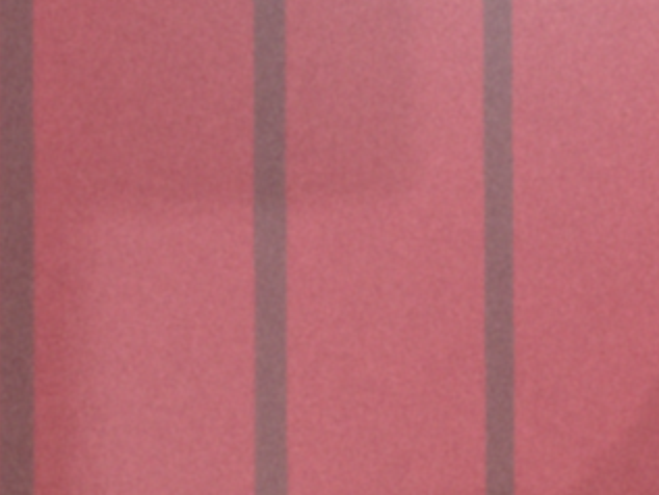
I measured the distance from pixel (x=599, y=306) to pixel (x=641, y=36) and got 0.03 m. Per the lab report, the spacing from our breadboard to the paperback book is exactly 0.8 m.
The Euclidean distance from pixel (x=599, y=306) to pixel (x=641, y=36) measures 0.03 m.
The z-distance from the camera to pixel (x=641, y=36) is 0.11 m.
